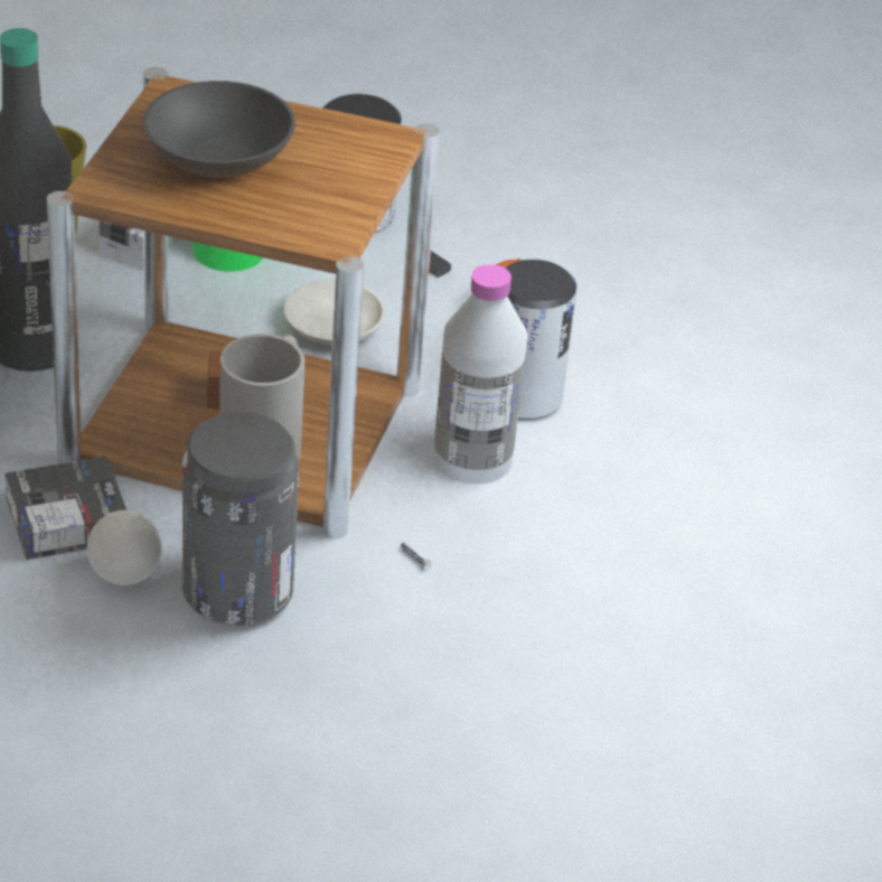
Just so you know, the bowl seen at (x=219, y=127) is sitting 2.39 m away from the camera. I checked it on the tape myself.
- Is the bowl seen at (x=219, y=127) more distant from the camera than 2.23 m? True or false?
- true
